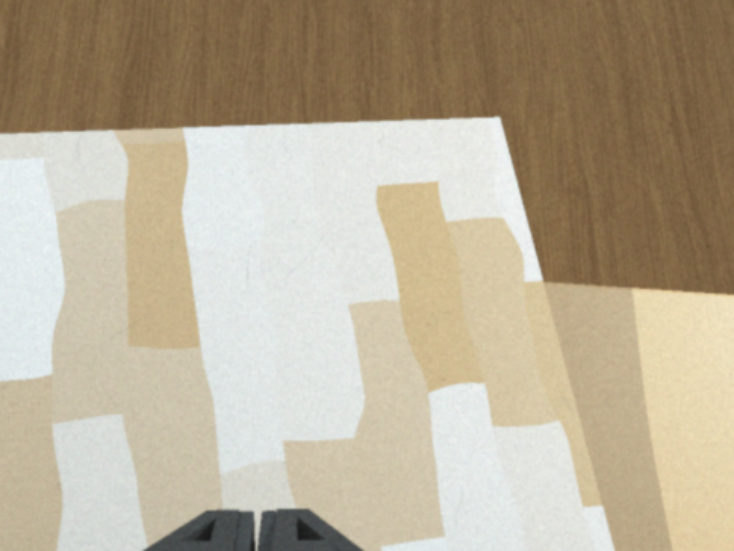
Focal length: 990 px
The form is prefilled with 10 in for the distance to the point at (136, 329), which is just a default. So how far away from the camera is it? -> 12.2 in
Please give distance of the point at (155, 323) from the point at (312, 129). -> 3.7 in
